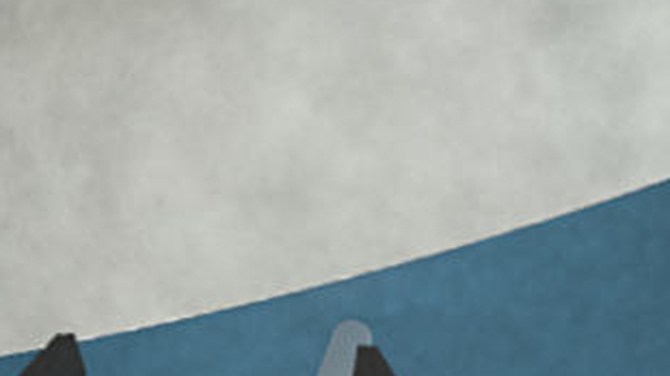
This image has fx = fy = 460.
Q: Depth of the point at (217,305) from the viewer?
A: 31.2 cm
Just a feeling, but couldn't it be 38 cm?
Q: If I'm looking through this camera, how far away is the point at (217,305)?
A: 31.2 cm
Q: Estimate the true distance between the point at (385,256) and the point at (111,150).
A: 21.6 cm
